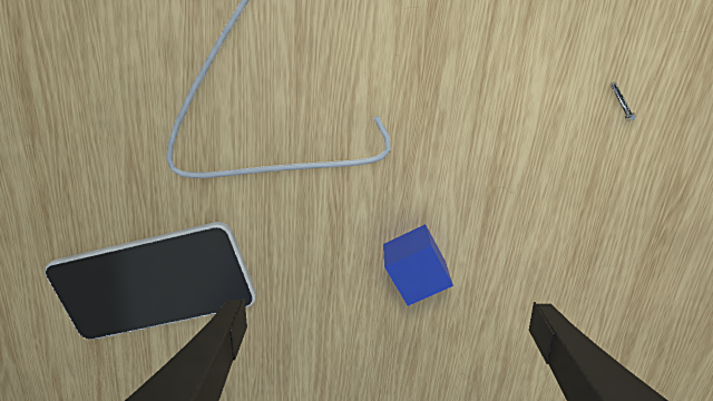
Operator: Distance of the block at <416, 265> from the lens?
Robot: 333mm.
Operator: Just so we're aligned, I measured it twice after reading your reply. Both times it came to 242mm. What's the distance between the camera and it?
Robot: 242mm.
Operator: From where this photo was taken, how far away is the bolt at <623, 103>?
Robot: 232mm.
